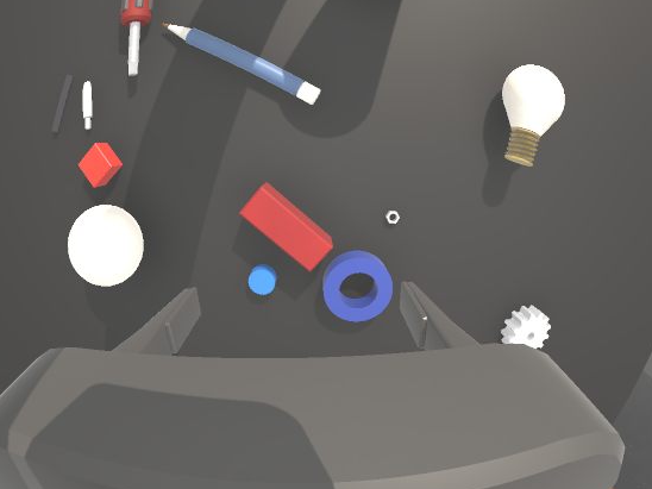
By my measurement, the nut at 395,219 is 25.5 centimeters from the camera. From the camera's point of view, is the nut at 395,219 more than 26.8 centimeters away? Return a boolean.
False
